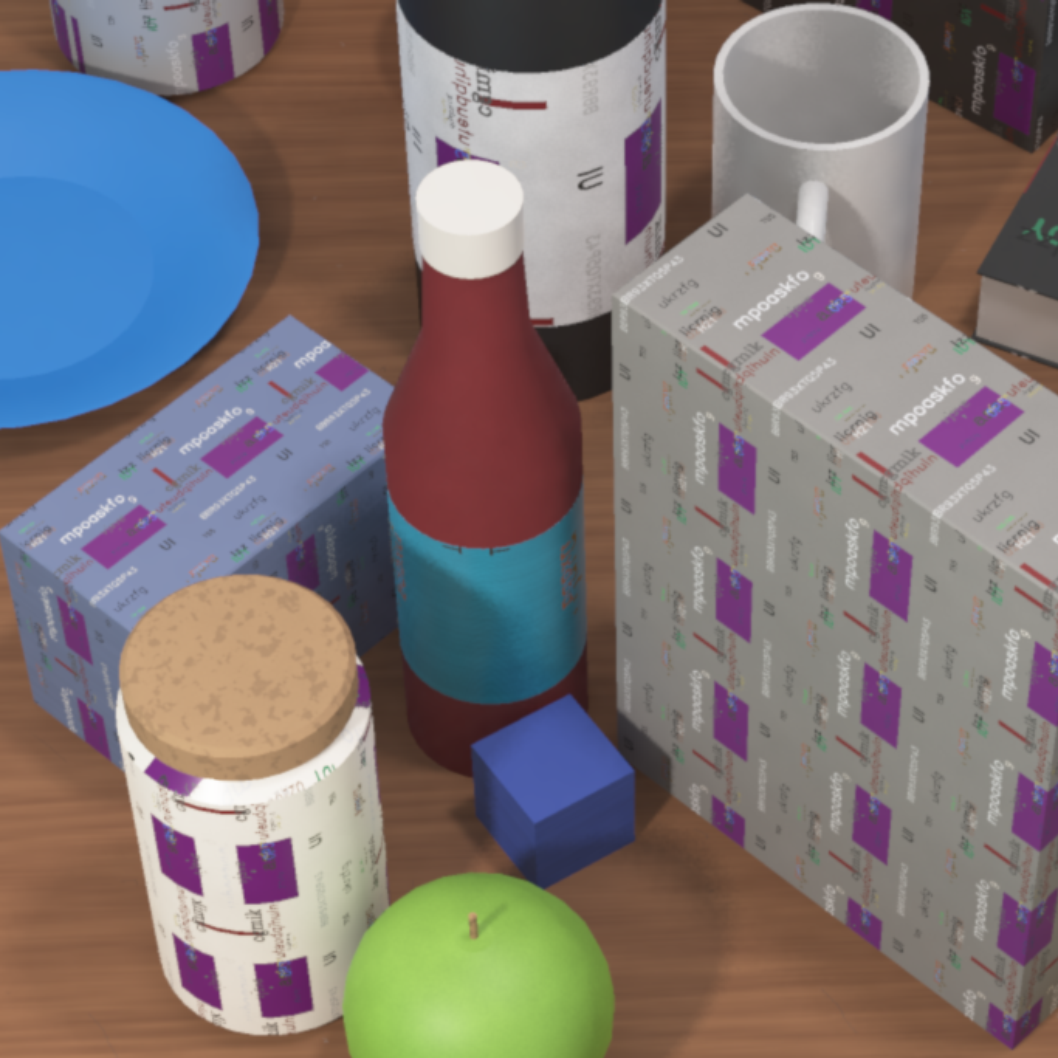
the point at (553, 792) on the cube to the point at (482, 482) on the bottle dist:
11.3 cm
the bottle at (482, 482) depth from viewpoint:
110.3 cm
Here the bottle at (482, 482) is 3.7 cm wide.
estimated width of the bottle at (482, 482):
3.7 cm
